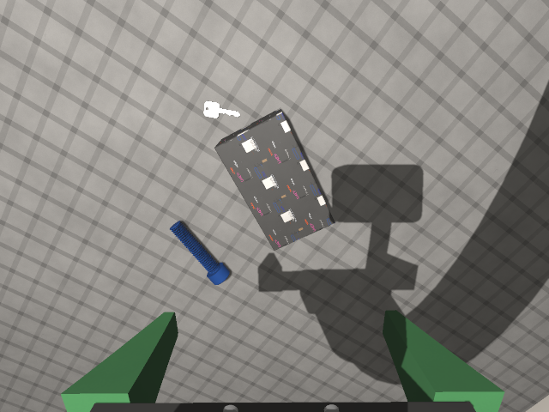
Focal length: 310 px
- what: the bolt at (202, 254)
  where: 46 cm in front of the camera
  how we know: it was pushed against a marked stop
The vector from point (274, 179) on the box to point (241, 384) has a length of 43.1 cm.
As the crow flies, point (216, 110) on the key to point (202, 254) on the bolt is 20.6 cm.
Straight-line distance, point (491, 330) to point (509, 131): 35 cm.
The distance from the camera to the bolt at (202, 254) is 46 cm.
